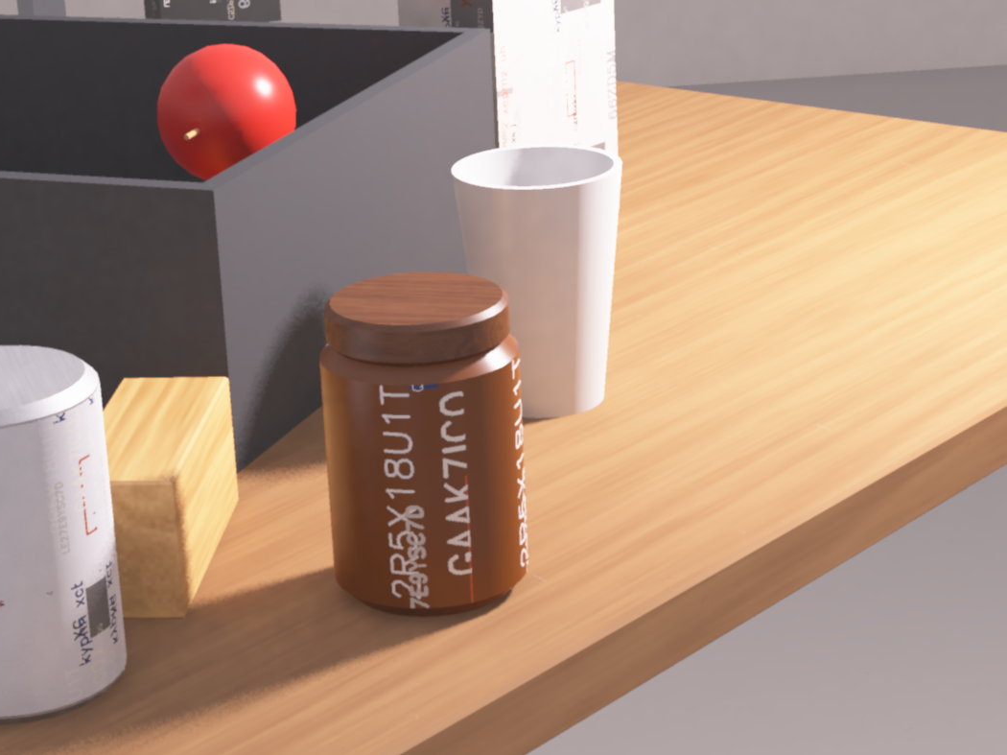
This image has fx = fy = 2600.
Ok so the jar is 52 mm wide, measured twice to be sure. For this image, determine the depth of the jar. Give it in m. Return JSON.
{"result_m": 0.676}
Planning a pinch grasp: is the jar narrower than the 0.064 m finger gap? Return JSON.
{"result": true}
